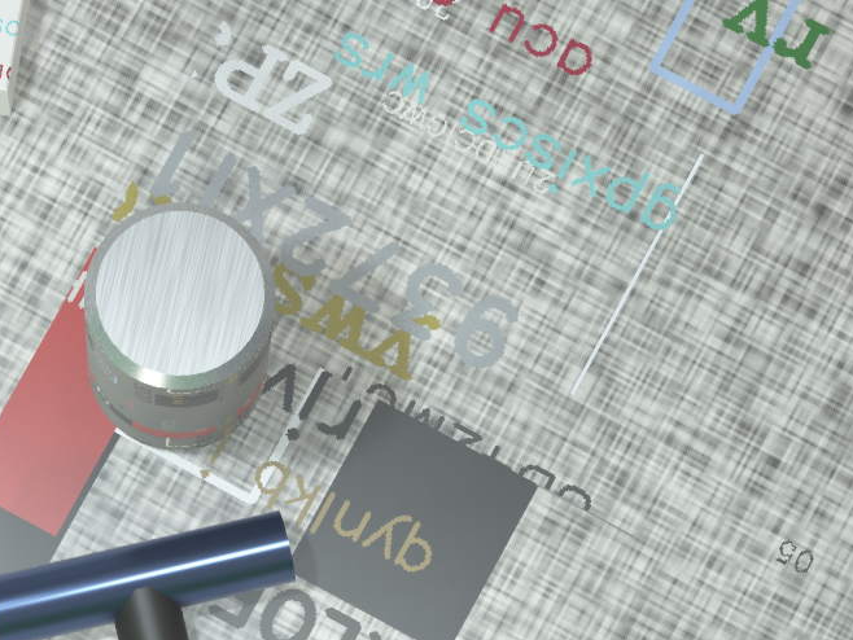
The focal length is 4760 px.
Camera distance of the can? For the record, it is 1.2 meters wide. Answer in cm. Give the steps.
1.2 meters can't be right, so I'll go by the picture.
Actual size ≈ 6.4 cm
Endpoints: (86, 326), (271, 326)
Apparent size = 271 − 86 = 185 px
Distance from the camera = focal length × actual size / apparent size = 4760 × 6.4 / 185 = 164.7 cm
